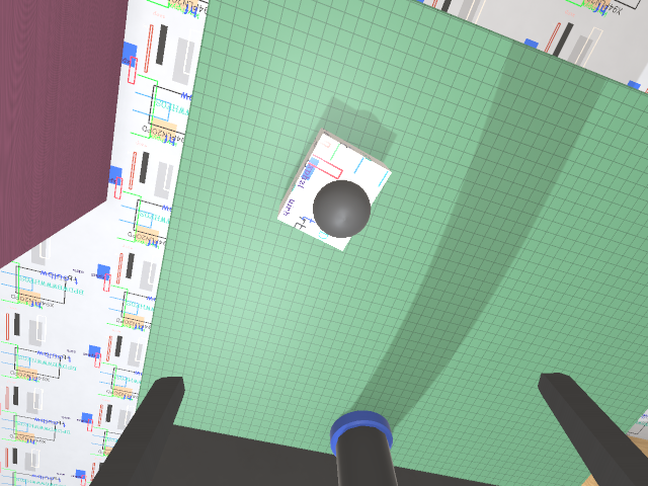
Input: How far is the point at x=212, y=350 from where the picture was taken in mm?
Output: Roughly 497mm
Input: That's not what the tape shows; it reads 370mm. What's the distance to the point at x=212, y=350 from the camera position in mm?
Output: 370mm
